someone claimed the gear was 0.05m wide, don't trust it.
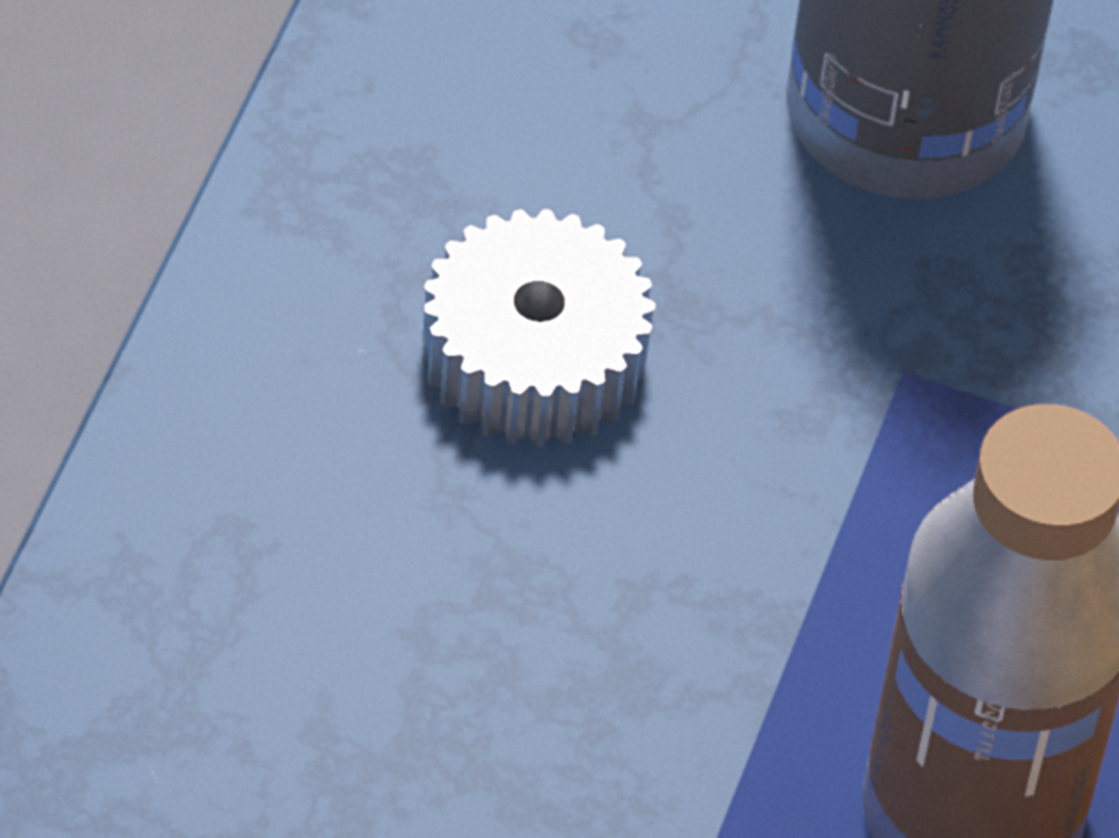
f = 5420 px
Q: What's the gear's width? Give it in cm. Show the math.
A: Depth ≈ 127.0 cm
Edge pixels: (423, 319), (649, 336)
Span in the image = √((649 - 423)² + (336 - 319)²) = 227 px
Actual span = depth · span in the image / focal length = 127.0 · 227 / 5420 = 5.3 cm
